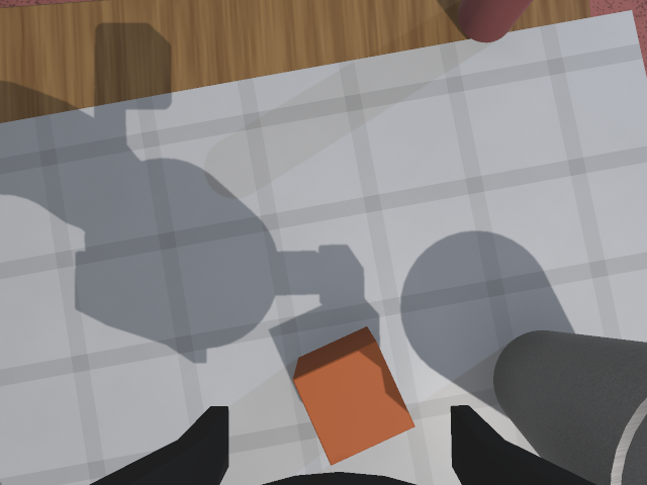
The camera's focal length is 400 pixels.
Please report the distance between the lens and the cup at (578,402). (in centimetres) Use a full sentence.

Relative to the camera, the cup at (578,402) sits at a depth of 13.9 centimetres.

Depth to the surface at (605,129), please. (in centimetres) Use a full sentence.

The distance from the camera to the surface at (605,129) is 22.6 centimetres.

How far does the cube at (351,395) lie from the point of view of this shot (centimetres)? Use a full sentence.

The range from the camera to the cube at (351,395) is 17.9 centimetres.

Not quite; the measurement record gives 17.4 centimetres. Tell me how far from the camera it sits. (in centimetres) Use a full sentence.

Relative to the camera, the cube at (351,395) sits at a depth of 17.4 centimetres.

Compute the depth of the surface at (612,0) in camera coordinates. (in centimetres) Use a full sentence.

The surface at (612,0) is at a depth of 115.8 centimetres.

